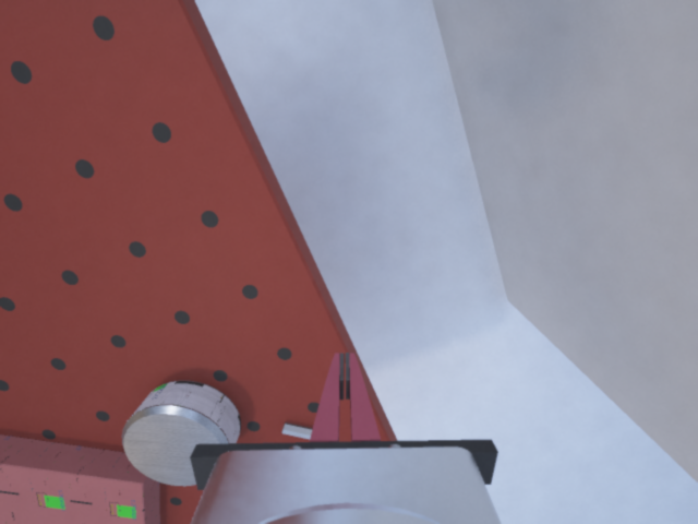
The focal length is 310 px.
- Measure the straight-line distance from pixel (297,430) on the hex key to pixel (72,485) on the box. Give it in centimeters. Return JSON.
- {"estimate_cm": 20.1}
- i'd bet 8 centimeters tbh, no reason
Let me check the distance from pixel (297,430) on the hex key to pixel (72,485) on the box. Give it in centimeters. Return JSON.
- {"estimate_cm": 20.1}
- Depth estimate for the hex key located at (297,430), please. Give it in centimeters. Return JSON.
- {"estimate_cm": 27.3}
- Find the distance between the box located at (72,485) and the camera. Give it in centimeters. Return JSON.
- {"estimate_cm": 27.1}
